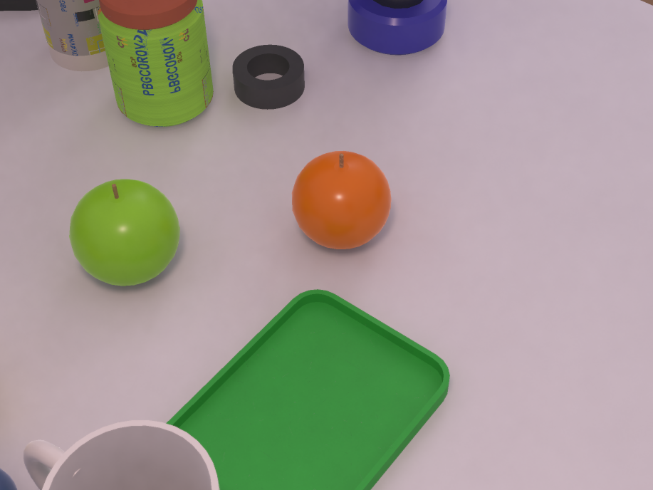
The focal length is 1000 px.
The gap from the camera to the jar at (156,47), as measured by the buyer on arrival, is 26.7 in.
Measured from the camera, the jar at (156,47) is 26.7 in away.
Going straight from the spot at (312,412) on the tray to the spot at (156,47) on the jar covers 10.8 in.
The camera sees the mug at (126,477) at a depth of 19.3 in.
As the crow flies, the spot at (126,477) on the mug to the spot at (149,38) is 12.3 in.
